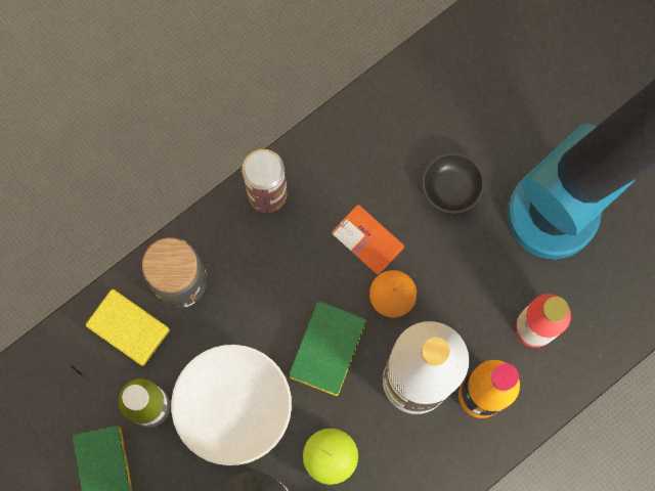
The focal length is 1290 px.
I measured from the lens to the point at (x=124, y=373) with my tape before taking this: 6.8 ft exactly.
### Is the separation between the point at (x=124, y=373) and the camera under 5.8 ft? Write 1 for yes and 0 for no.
0

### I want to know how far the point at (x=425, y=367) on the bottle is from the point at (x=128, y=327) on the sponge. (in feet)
Straight line: 1.8 ft.

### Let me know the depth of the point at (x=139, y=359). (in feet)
The depth is 6.7 ft.

